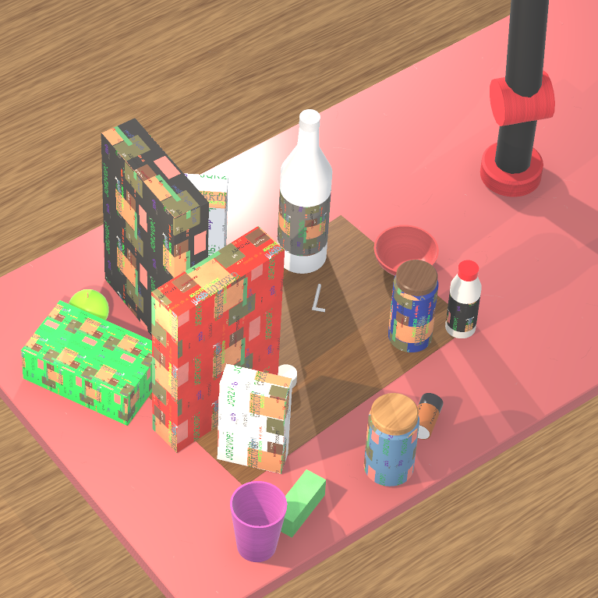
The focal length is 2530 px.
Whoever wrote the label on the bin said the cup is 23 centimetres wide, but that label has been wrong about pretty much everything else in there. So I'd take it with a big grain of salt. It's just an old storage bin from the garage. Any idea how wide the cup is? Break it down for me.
Depth ≈ 339.7 cm
Endpoints: (233, 521), (282, 521)
Size in pixels = 282 - 233 = 49 px
Actual size = depth · size in pixels / focal length = 339.7 · 49 / 2530 = 6.6 cm
